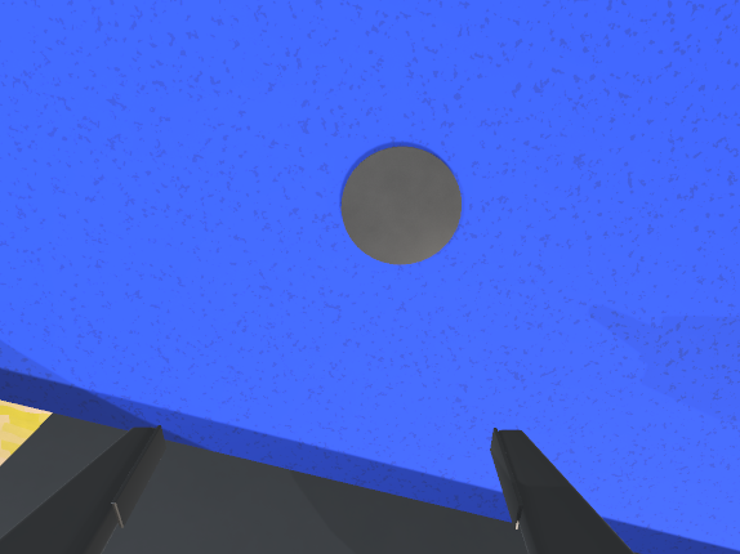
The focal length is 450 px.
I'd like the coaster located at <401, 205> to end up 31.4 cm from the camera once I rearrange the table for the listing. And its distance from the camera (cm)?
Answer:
Roughly 34.1 cm.
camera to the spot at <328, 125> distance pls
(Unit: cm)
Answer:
Roughly 32.3 cm.
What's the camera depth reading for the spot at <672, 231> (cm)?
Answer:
Roughly 34.9 cm.
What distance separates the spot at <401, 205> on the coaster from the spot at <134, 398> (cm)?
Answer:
Roughly 30.4 cm.
